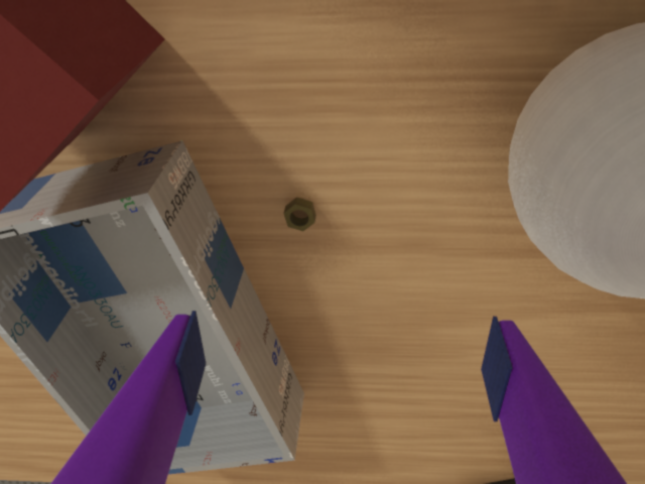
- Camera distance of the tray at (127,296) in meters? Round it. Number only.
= 0.22
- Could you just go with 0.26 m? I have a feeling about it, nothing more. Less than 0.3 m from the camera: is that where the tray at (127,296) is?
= yes
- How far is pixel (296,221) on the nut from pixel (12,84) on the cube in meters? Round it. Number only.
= 0.1
